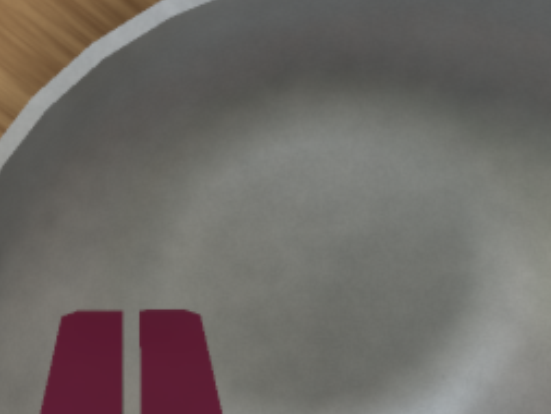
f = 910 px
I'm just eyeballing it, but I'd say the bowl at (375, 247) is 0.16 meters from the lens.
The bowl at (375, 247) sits 0.2 meters from the camera.
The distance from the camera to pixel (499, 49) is 0.17 meters.
